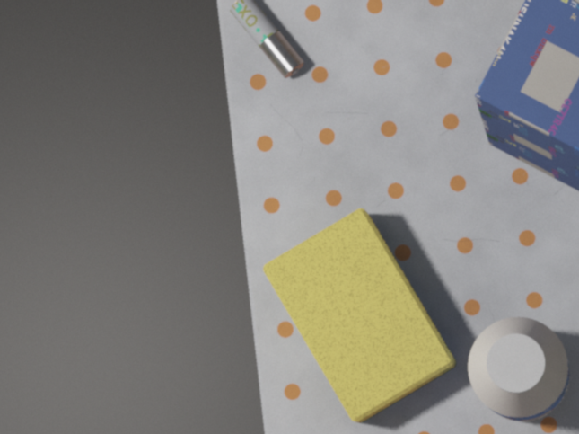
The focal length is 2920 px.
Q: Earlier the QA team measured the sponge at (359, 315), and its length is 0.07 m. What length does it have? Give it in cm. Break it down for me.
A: Physical size ≈ 7.0 cm (as stated)
No estimate is needed, so the answer is 7.0 cm.
